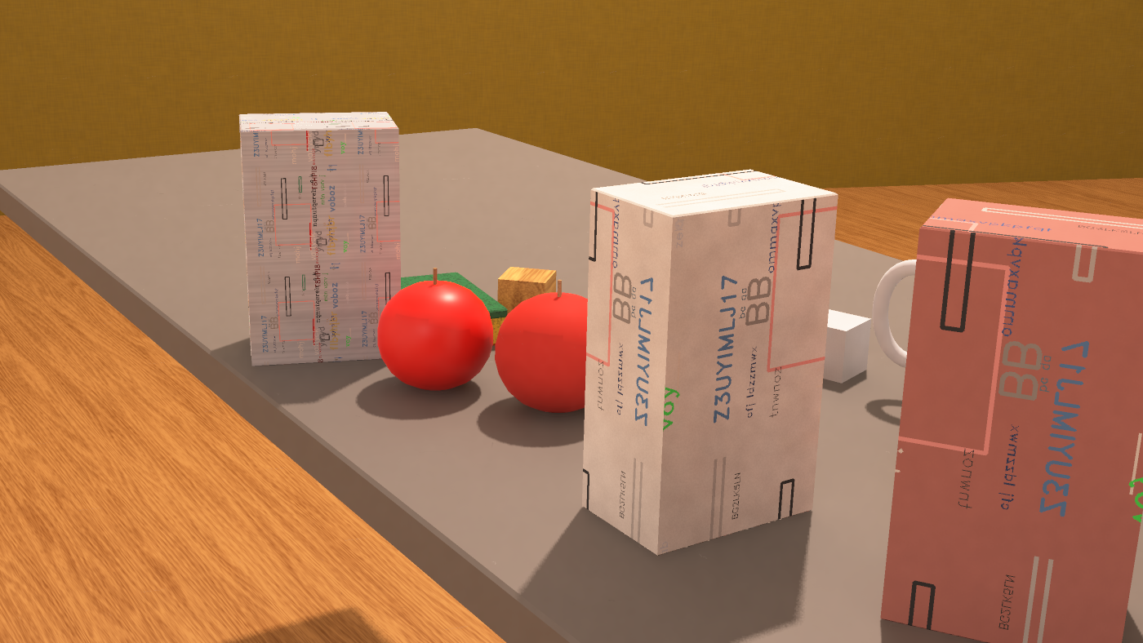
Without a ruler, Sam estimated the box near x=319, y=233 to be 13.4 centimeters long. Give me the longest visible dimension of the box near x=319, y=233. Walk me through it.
Depth ≈ 92.5 cm
Edges: (318, 113), (330, 361)
Size in pixels = √((330 − 318)² + (361 − 113)²) = 248 px
Focal length ≈ 1410 px
Real size = depth × size in pixels ÷ focal length = 92.5 × 248 ÷ 1410 = 16.3 cm
